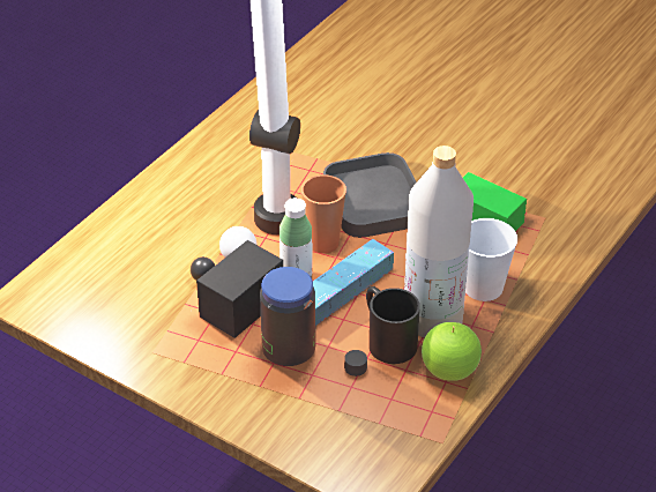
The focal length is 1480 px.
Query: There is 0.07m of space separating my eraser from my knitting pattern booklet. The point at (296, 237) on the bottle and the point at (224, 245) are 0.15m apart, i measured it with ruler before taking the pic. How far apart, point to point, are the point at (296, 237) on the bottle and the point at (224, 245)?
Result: 0.15m
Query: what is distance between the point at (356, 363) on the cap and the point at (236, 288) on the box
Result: 0.22m
